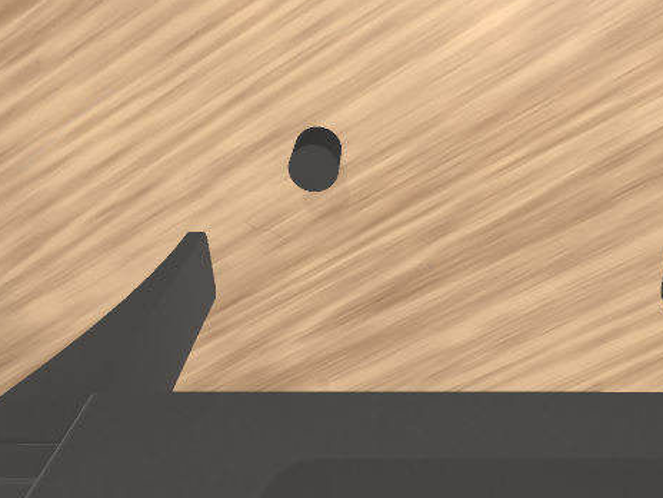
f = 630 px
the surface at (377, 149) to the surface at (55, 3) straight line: 123mm
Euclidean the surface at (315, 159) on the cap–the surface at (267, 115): 29mm
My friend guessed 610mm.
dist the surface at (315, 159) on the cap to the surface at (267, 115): 29mm
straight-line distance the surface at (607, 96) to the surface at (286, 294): 153mm
